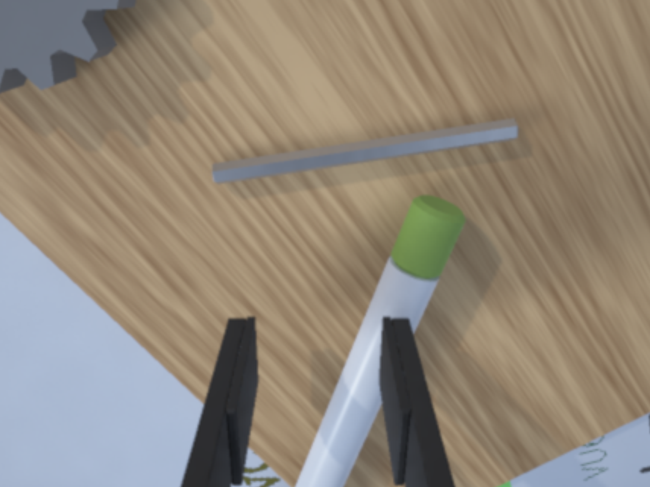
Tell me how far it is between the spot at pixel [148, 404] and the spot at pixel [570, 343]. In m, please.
0.101

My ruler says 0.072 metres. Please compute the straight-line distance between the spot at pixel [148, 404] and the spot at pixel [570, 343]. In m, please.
0.072

